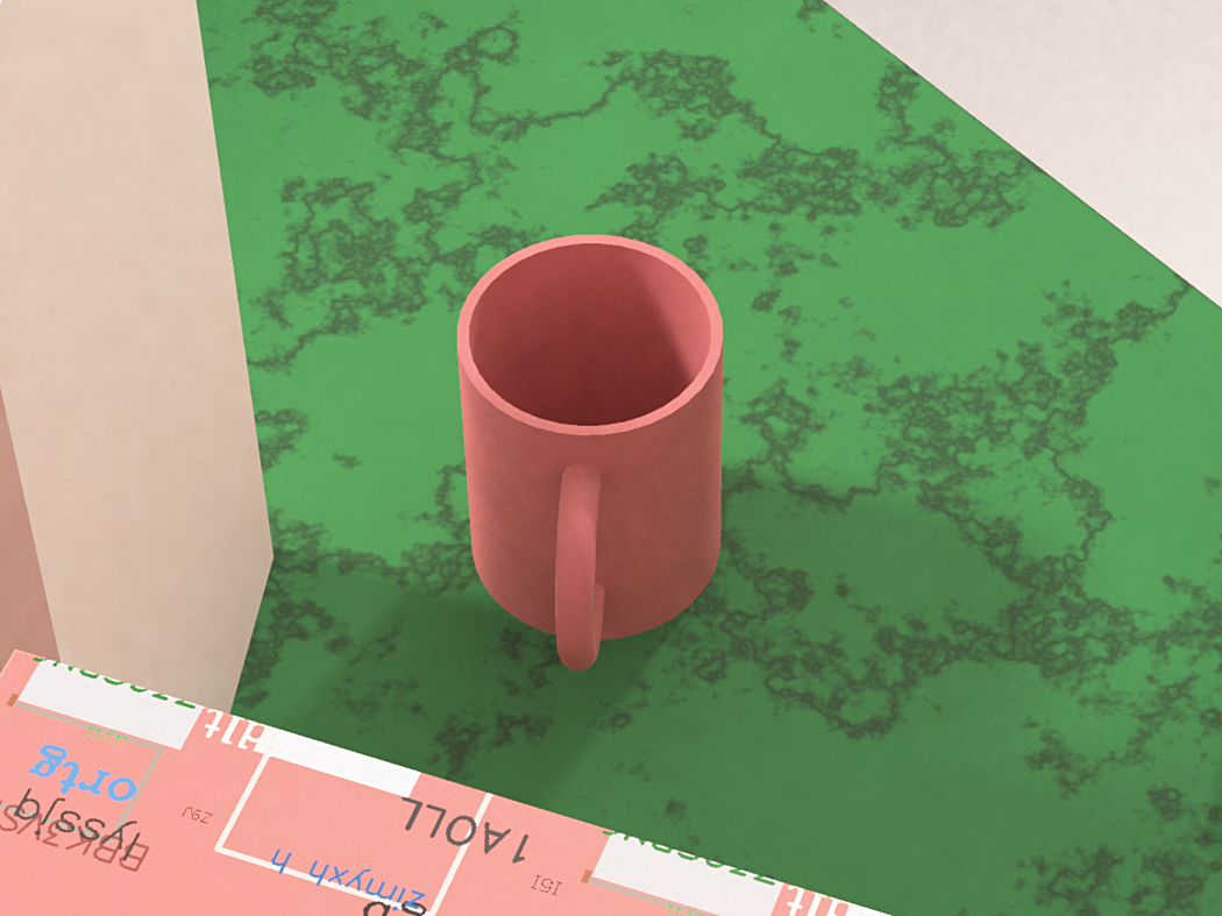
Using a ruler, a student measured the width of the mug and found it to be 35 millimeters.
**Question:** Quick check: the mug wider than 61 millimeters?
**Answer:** No

